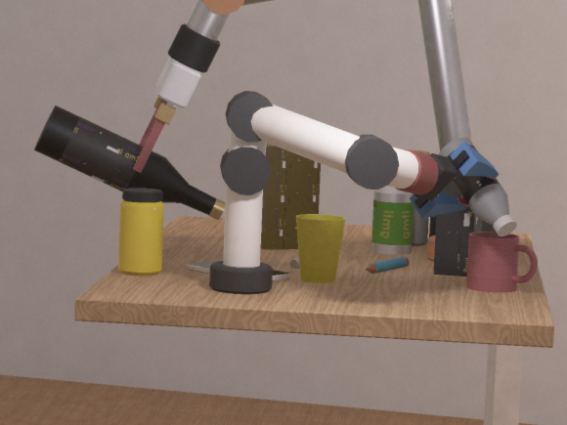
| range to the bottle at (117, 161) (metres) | 2.99 |
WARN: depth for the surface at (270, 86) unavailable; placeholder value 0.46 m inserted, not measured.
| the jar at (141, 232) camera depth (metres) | 2.79 |
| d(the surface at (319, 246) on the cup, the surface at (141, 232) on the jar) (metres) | 0.25 |
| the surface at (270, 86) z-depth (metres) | 6.26 |
